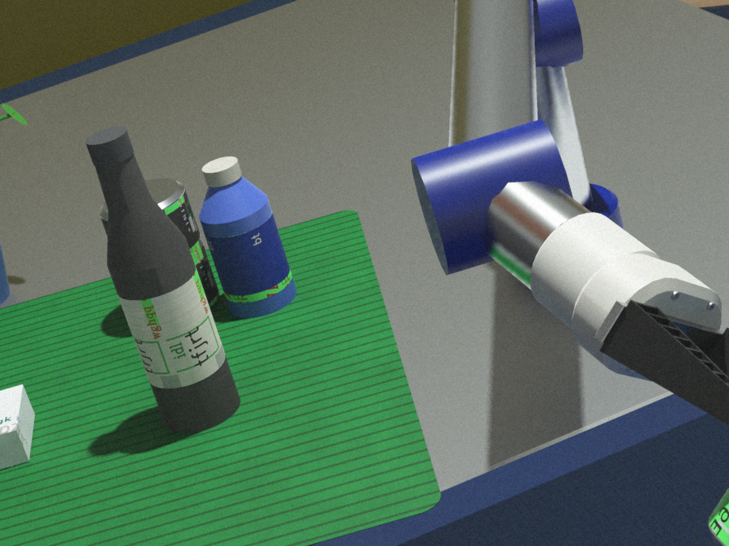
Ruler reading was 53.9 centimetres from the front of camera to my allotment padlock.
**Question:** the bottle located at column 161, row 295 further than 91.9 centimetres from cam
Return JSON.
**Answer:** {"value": true}

